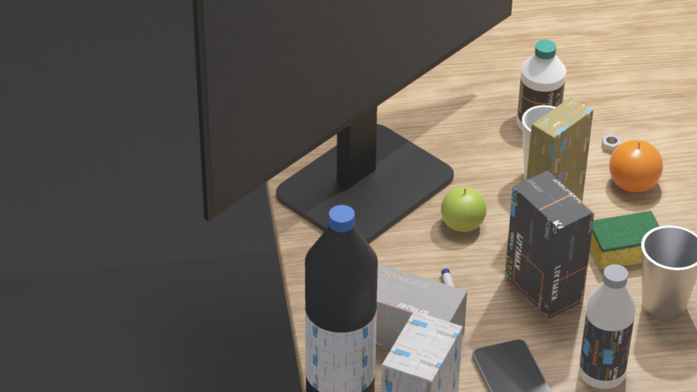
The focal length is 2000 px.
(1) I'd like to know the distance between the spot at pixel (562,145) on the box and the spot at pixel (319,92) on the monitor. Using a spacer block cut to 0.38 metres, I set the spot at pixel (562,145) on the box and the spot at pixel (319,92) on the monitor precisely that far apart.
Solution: 0.38 metres.
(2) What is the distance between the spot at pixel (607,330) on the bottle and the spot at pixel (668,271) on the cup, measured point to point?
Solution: 0.16 metres.
